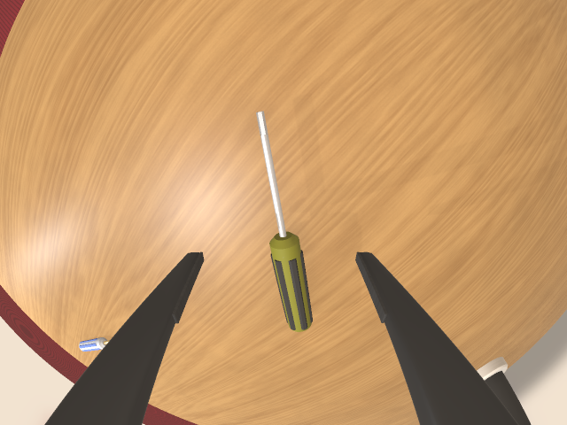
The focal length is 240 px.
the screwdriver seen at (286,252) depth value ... 11.3 cm.
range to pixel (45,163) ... 10.7 cm.
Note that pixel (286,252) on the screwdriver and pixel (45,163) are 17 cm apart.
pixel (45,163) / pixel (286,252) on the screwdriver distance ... 17 cm.
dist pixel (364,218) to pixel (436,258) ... 6.3 cm.
